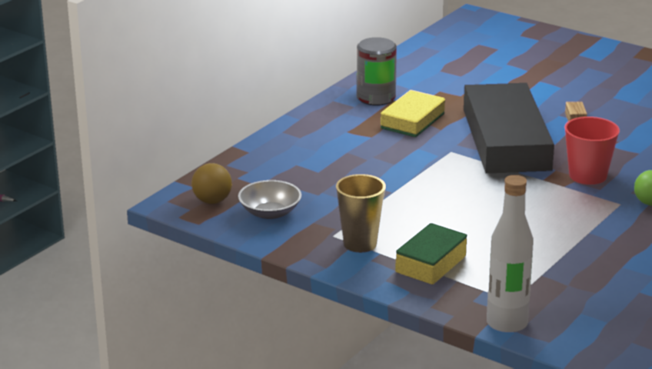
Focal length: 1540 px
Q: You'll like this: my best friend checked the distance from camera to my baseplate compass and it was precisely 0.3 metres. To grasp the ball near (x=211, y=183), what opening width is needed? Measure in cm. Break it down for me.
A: Distance from the camera ≈ 251.1 cm
Edges: (197, 169), (225, 197)
Size in pixels = √((225 − 197)² + (197 − 169)²) = 40 px
Real size = distance from the camera × size in pixels ÷ focal length = 251.1 × 40 ÷ 1540 = 6.5 cm
